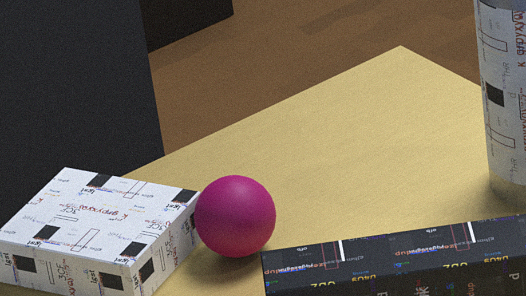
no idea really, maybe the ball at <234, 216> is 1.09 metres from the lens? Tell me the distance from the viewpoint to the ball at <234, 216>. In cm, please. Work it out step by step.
Actual size ≈ 4.2 cm
Edges: (195, 210), (275, 222)
Apparent size = √((275 − 195)² + (222 − 210)²) = 81 px
Focal length ≈ 2460 px
Depth = focal length × actual size / apparent size = 2460 × 4.2 / 81 = 127.6 cm
